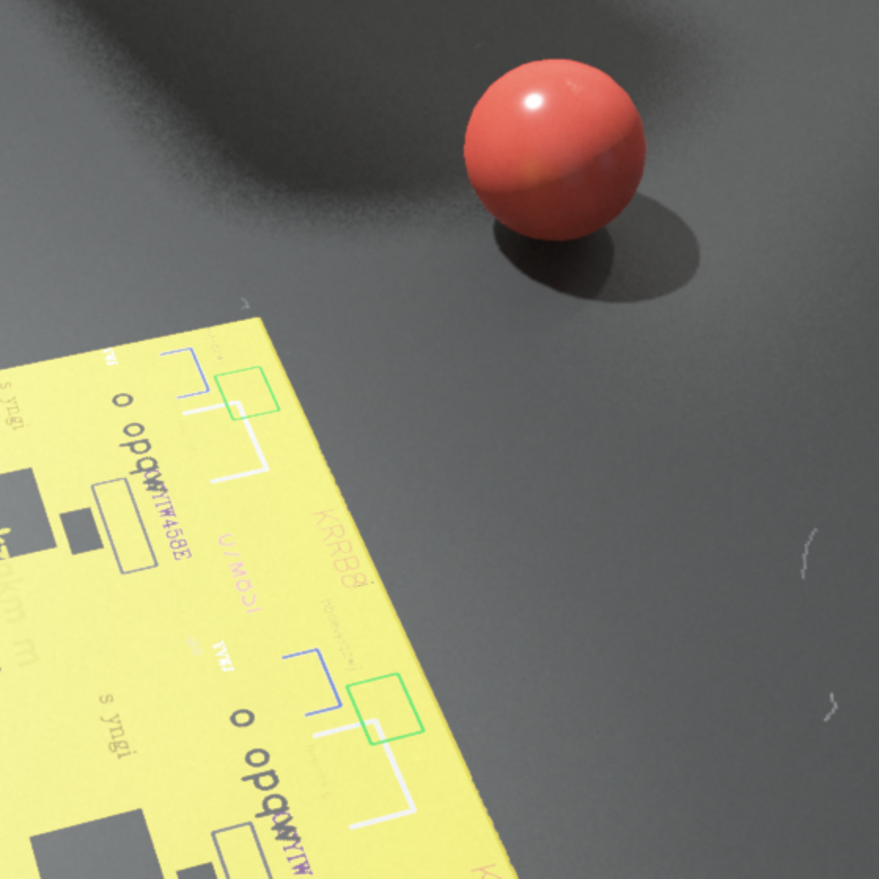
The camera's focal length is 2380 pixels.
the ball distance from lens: 54.3 centimeters
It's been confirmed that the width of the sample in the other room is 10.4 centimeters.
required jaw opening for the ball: 4.1 centimeters
